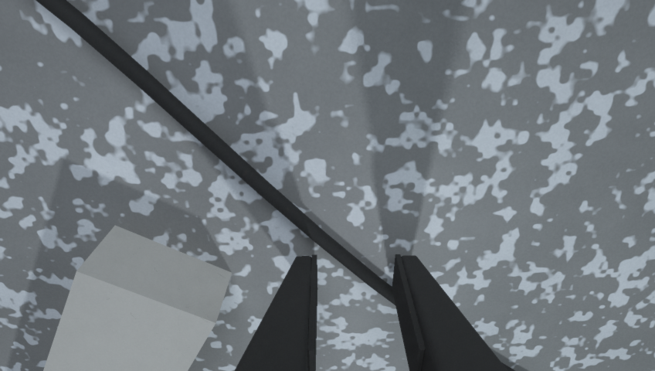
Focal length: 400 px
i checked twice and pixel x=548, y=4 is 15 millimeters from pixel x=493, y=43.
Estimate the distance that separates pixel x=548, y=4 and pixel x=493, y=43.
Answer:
15 millimeters.
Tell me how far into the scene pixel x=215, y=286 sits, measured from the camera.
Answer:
130 millimeters.
